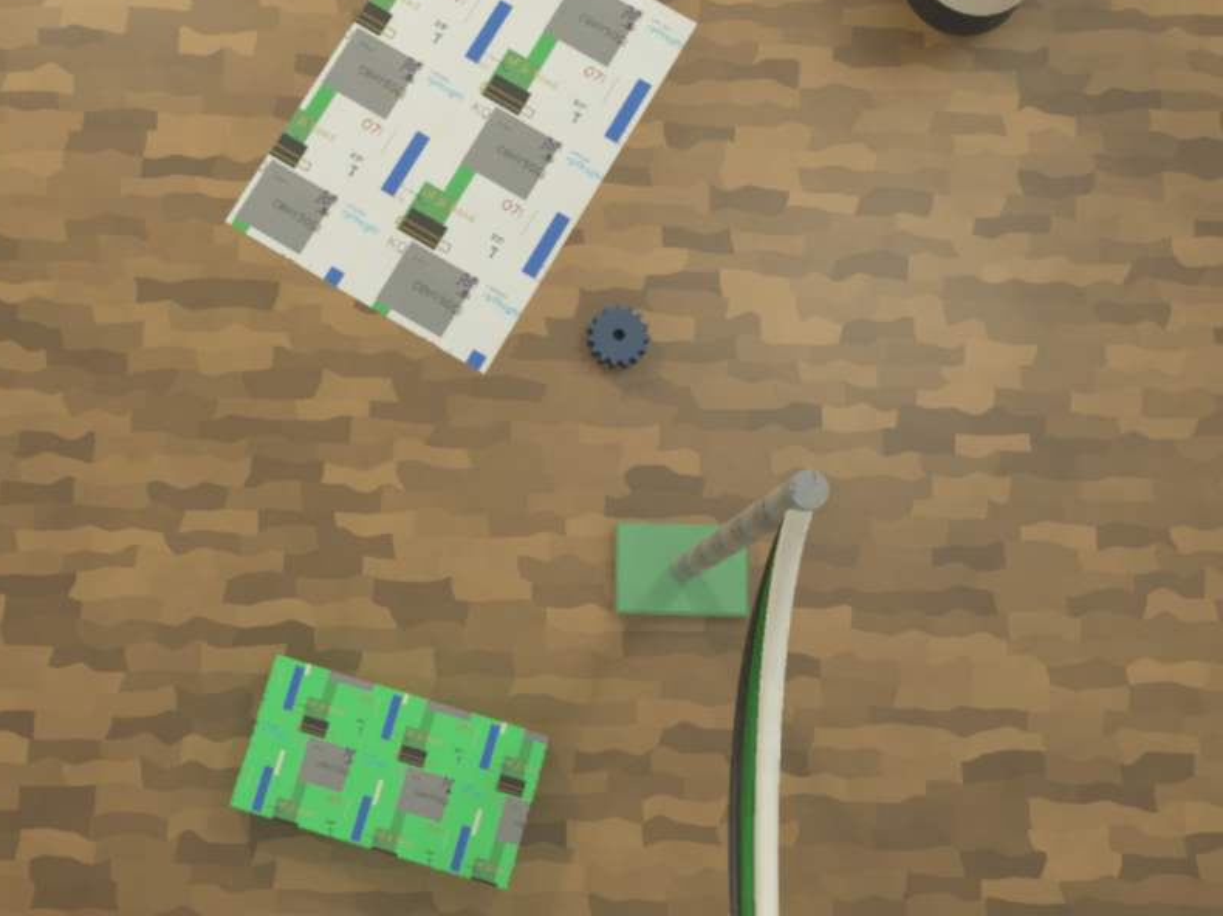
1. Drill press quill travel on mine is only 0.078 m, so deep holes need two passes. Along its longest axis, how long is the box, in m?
0.181 m.
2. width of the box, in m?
0.097 m.
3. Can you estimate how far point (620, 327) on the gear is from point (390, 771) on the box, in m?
0.332 m.
